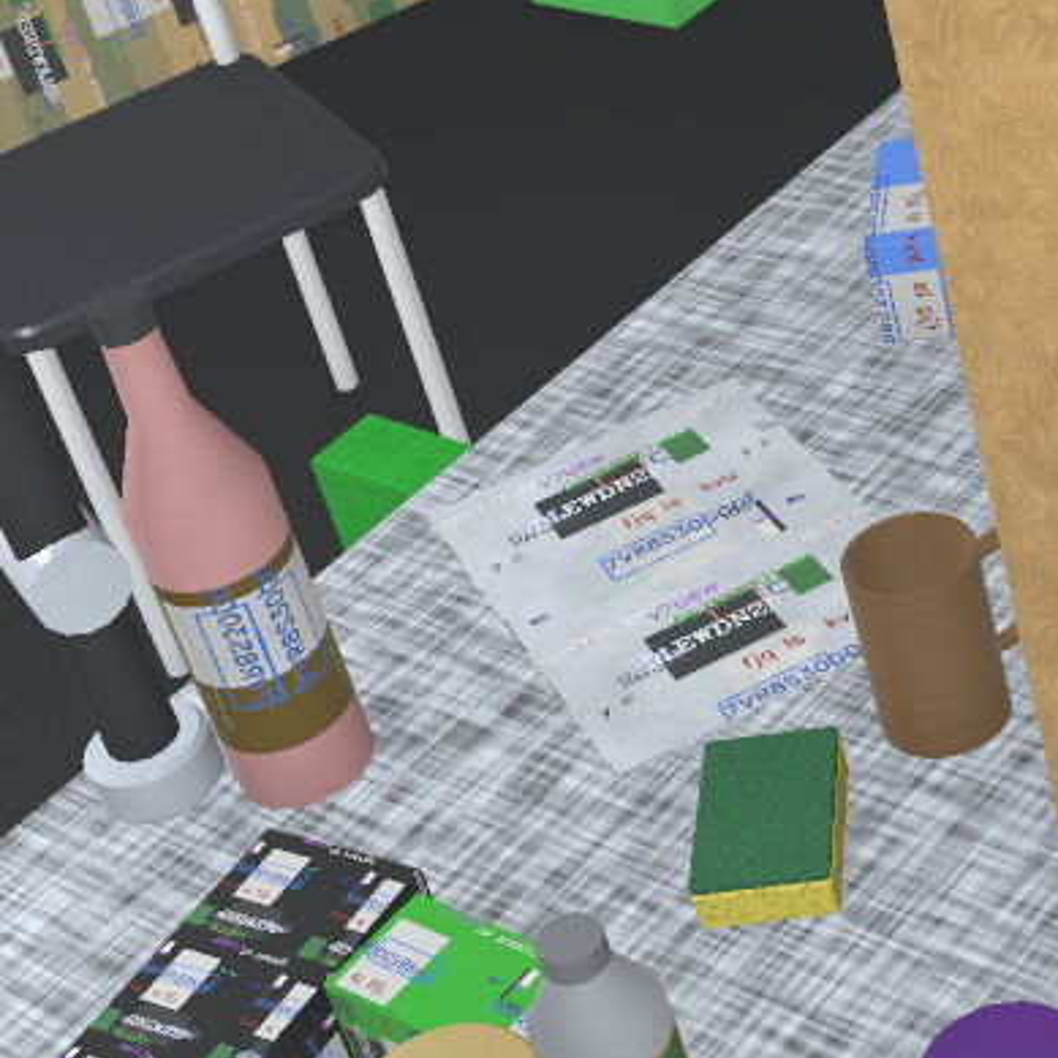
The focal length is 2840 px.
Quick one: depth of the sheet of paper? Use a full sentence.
Relative to the camera, the sheet of paper sits at a depth of 1.618m.
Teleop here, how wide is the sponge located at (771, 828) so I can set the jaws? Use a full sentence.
The width of the sponge located at (771, 828) is 0.074m.
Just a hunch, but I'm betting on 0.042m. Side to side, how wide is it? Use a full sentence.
The physical width of the sponge located at (771, 828) comes out to 0.074m.
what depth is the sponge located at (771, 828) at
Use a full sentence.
The sponge located at (771, 828) is at a depth of 1.382m.
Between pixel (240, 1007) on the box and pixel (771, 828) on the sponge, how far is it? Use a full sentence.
The vector from pixel (771, 828) on the sponge to pixel (240, 1007) on the box has a length of 0.264m.
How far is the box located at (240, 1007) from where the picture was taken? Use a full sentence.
The box located at (240, 1007) is at a depth of 1.304m.
